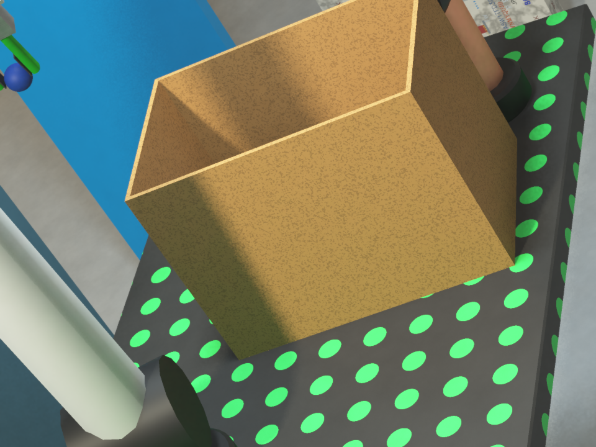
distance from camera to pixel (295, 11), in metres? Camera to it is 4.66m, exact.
4.66

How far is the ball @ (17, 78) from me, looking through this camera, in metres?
2.09

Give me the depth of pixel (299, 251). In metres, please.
2.02

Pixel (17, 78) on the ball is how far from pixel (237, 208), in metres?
0.27

